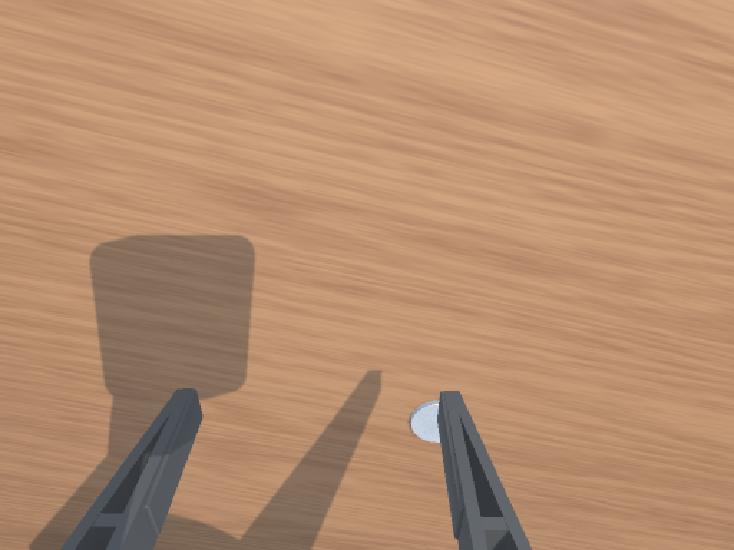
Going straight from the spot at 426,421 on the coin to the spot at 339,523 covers 68 mm.
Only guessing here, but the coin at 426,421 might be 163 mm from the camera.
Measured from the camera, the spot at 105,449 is 170 mm away.
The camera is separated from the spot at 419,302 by 134 mm.
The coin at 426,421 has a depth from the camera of 157 mm.
